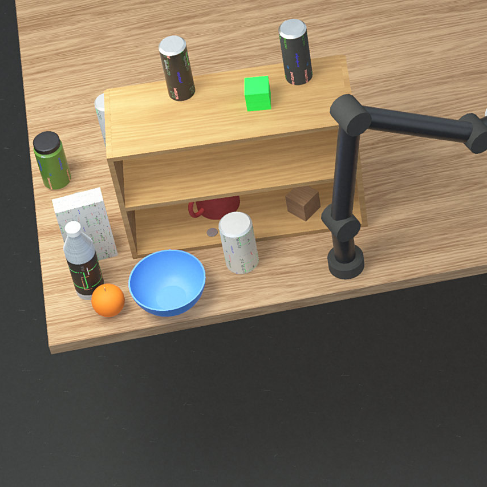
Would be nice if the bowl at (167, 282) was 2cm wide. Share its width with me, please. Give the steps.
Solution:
Distance from the camera ≈ 379.3 cm
Endpoints: (128, 283), (205, 283)
Apparent size = 205 - 128 = 77 px
Focal length ≈ 1920 px
True size = distance from the camera × apparent size / focal length = 379.3 × 77 / 1920 = 15.2 cm
